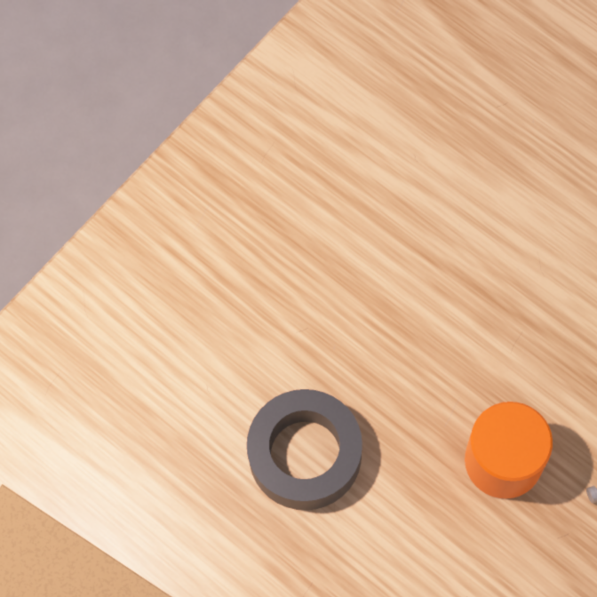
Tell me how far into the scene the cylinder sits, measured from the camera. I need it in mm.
~674 millimeters
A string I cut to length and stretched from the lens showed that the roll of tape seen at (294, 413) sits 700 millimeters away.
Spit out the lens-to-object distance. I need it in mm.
700 millimeters
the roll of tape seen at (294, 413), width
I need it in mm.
~52 millimeters
